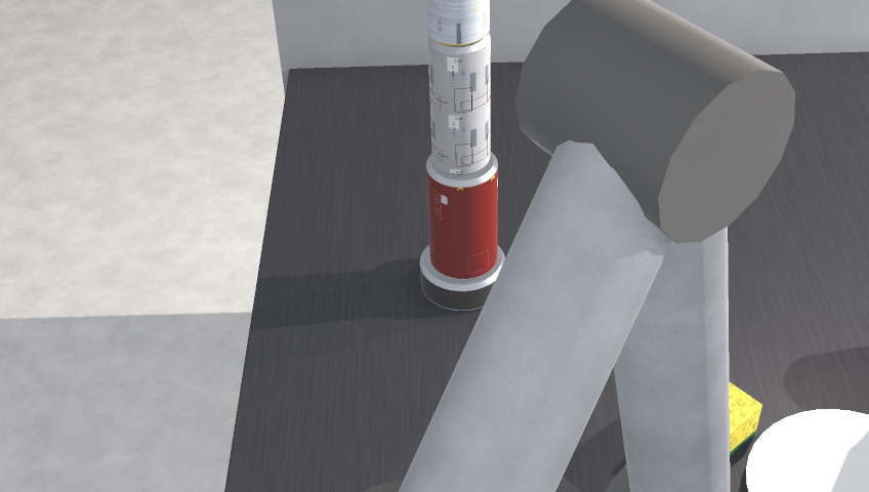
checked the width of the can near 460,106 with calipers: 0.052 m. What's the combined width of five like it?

0.26 m

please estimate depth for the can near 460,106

~1.019 m

